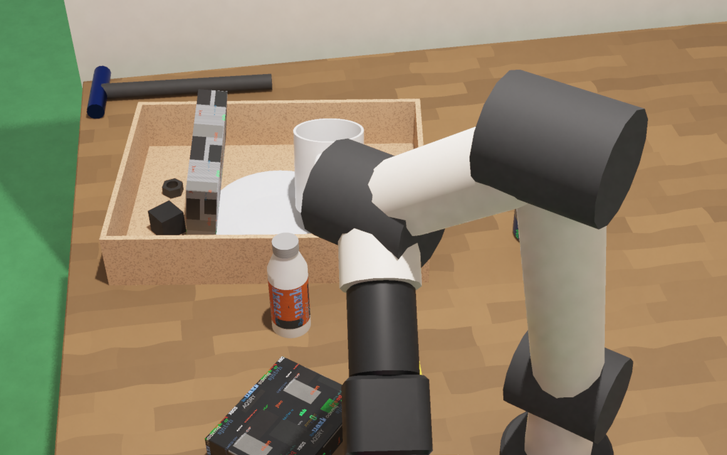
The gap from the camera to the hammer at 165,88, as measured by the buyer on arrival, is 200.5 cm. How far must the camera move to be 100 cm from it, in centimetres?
Going by the figure you gave, it's 100.5 cm.
